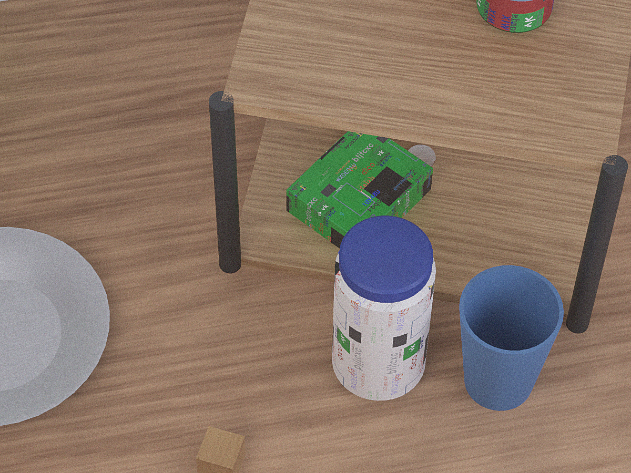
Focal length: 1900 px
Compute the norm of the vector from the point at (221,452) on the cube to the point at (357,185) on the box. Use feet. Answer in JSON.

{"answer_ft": 0.8}

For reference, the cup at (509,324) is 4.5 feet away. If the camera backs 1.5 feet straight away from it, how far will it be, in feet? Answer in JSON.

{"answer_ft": 6}

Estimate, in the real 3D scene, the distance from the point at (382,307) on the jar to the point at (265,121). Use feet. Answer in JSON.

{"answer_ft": 1}

